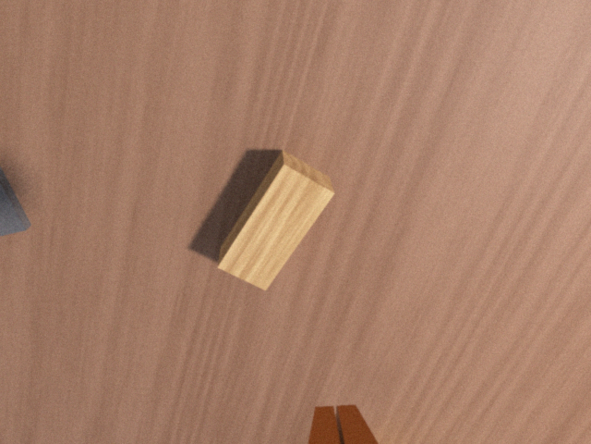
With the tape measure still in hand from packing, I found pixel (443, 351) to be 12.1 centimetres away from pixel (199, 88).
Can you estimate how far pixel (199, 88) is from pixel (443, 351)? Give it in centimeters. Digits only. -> 12.1
